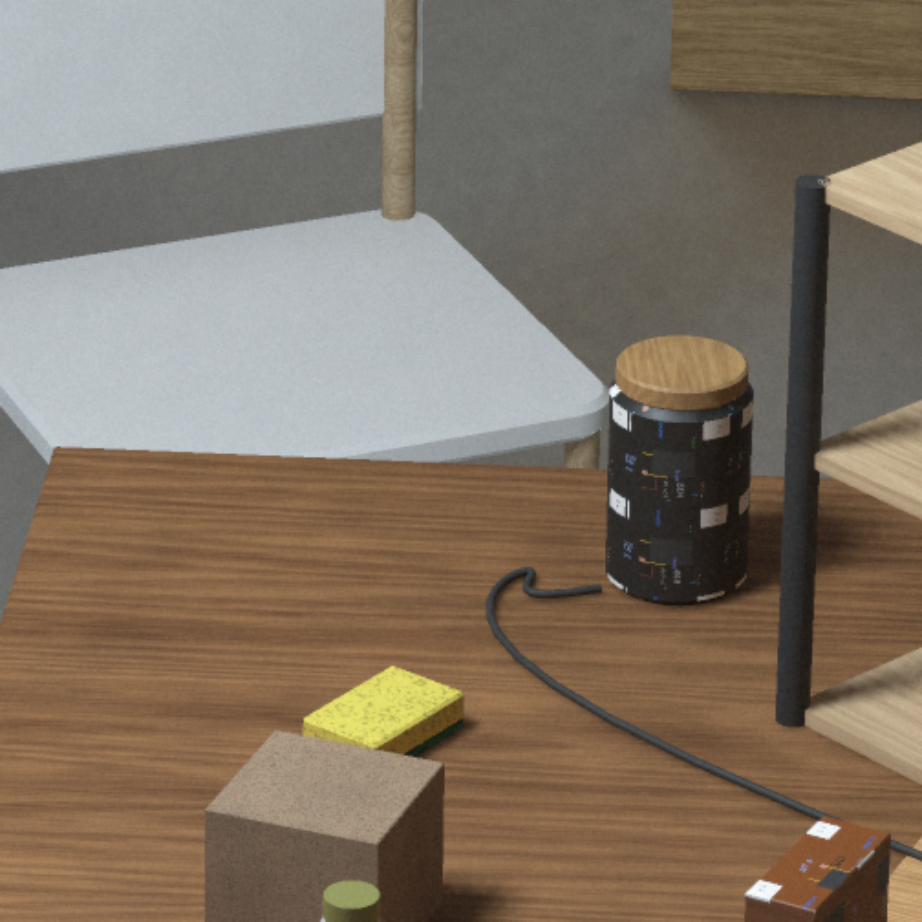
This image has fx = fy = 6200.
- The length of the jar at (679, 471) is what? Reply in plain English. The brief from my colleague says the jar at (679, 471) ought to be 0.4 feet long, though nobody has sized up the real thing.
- I'd put the jar at (679, 471) at 0.5 feet.
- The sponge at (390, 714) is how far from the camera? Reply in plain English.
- Roughly 12 feet.
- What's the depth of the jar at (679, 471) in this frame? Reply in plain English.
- 12.5 feet or so.
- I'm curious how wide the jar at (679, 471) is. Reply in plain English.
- 0.3 feet or so.
